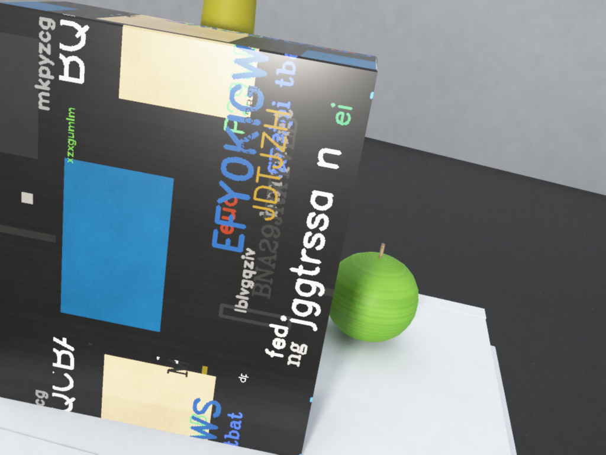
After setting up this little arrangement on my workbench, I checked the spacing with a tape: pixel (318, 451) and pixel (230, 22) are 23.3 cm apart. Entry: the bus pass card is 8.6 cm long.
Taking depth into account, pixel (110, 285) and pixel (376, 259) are 18.9 cm apart.
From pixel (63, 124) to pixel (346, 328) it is 22.7 cm.
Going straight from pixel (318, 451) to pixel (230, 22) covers 23.3 cm.
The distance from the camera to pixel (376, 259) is 42 cm.
